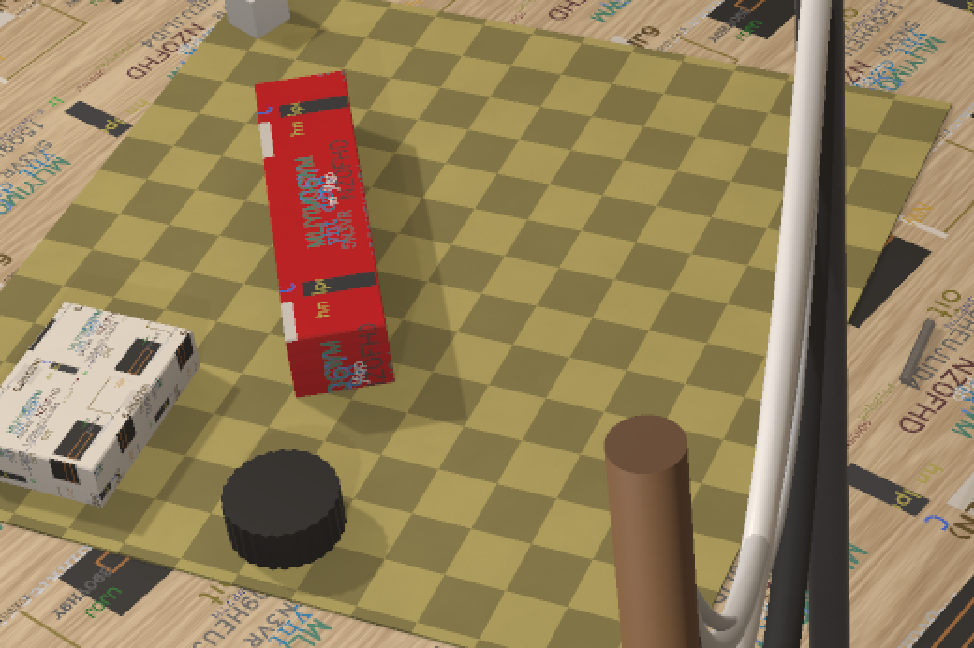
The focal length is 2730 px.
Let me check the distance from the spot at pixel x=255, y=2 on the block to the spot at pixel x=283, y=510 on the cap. Roughly 37.5 cm.
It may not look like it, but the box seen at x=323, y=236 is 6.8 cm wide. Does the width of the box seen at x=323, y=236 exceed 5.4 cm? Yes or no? Yes.
